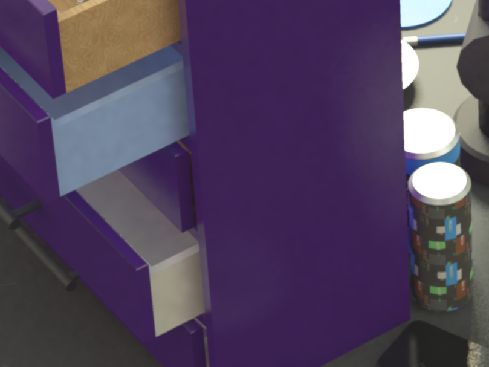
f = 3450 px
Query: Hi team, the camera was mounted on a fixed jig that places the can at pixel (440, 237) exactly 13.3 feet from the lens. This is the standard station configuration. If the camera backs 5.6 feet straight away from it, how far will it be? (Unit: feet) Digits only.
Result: 18.9
